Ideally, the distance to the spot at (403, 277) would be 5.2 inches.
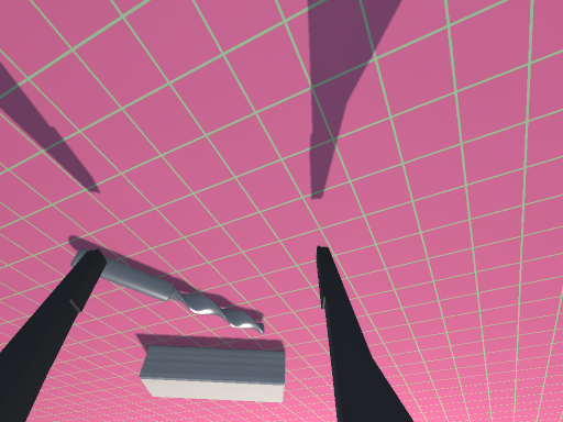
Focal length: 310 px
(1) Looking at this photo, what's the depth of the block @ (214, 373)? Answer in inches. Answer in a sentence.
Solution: The block @ (214, 373) has a depth from the camera of 9.3 inches.
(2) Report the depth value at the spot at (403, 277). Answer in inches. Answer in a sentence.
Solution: Along the camera's viewing axis, the spot at (403, 277) is 7.2 inches out.
